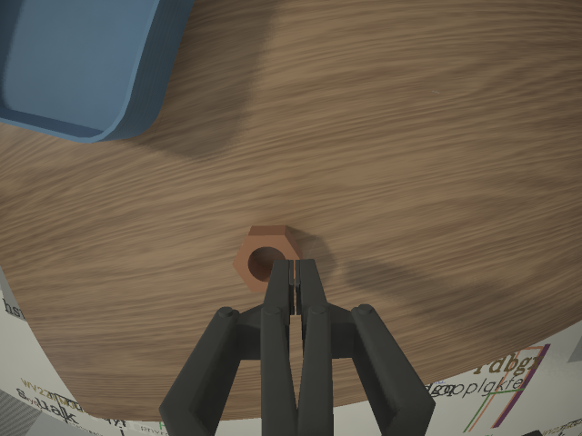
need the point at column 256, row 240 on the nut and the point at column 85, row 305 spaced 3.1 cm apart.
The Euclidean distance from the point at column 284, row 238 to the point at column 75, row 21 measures 18.2 cm.
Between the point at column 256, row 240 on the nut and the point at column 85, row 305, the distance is 14.5 cm.
